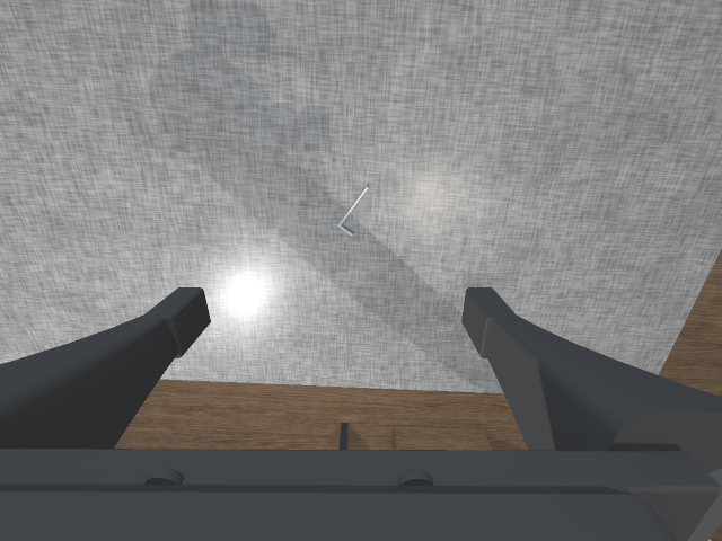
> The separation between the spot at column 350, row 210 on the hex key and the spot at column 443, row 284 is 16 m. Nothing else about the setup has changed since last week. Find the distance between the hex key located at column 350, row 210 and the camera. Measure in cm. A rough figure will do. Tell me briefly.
Approximately 38 cm.
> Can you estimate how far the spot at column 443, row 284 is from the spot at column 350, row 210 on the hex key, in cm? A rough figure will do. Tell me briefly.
It looks closer to 16 cm, so I'd double-check that 16 m.
